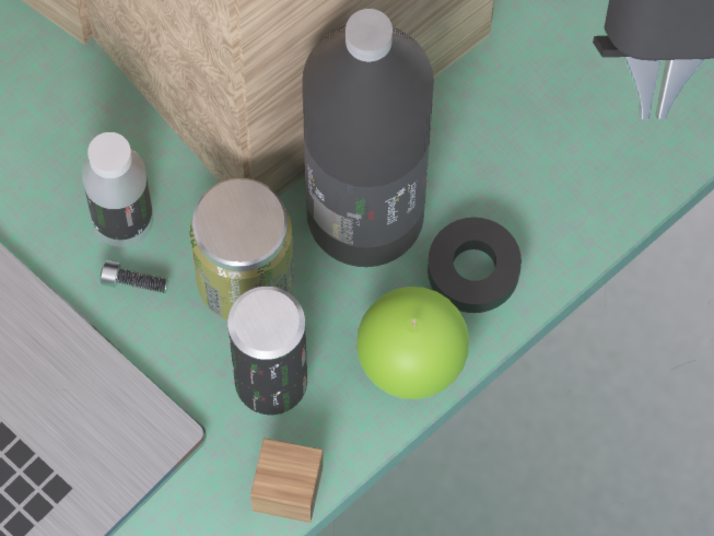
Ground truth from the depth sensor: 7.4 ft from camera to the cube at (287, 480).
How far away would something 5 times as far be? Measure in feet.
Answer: 37
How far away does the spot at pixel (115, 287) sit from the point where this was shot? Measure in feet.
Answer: 7.8
